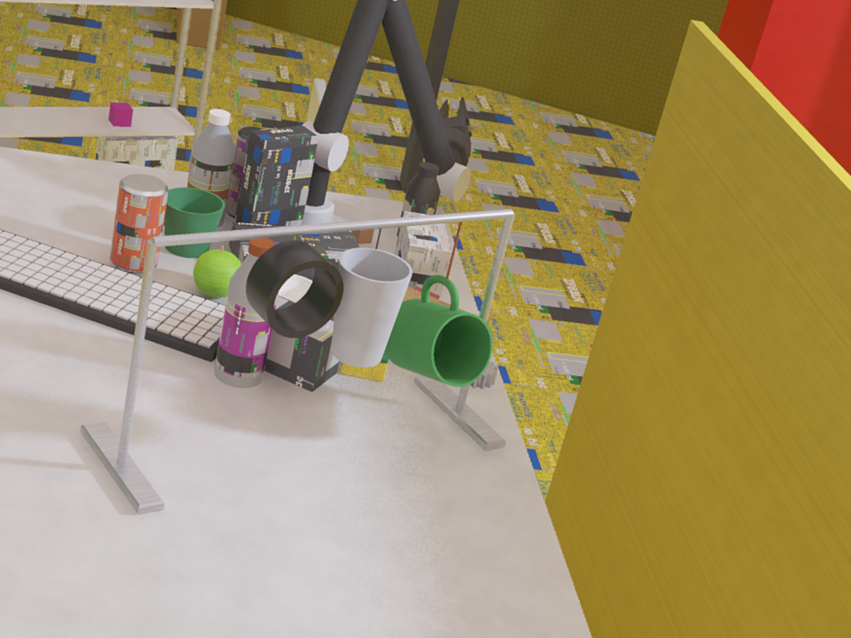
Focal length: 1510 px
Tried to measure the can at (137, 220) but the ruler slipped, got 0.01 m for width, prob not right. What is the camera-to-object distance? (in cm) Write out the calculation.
Physical span ≈ 6.5 cm
Endpoints: (114, 220), (162, 226)
Apparent span = √((162 - 114)² + (226 - 220)²) = 48 px
Depth = focal length × physical span / apparent span = 1510 × 6.5 / 48 = 204.5 cm
